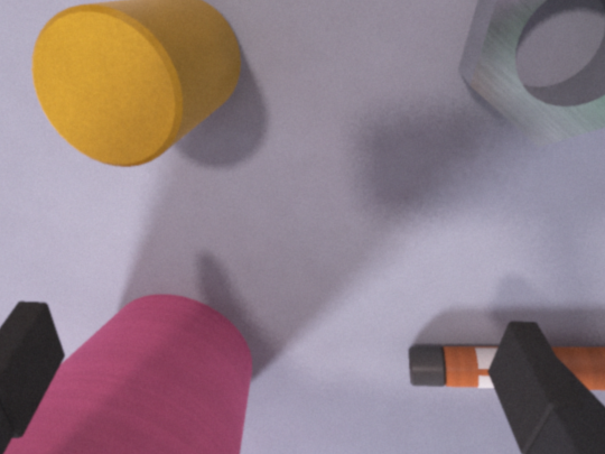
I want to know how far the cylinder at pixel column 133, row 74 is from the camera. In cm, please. approx. 9 centimetres
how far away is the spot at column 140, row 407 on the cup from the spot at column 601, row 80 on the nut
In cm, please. approx. 14.1 centimetres
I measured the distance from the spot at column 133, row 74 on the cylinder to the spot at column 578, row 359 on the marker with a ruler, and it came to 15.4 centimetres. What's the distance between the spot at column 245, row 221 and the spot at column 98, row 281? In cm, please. approx. 6.9 centimetres
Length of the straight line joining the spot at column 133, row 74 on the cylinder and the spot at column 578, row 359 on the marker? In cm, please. 15.4 centimetres
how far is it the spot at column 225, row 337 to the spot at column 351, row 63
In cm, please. approx. 10.4 centimetres
